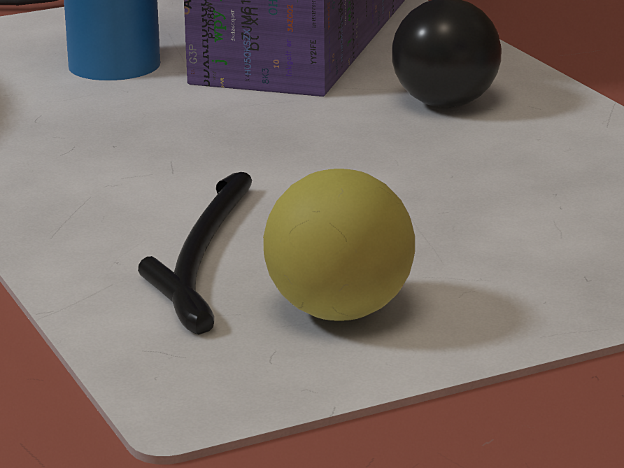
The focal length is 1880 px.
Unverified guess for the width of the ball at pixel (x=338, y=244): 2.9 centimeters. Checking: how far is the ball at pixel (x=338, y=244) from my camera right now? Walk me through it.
Physical size ≈ 4.2 cm
Endpoints: (263, 244), (414, 244)
Size in the image = 414 − 263 = 151 px
Depth = focal length × physical size ÷ size in the image = 1880 × 4.2 ÷ 151 = 52.3 cm
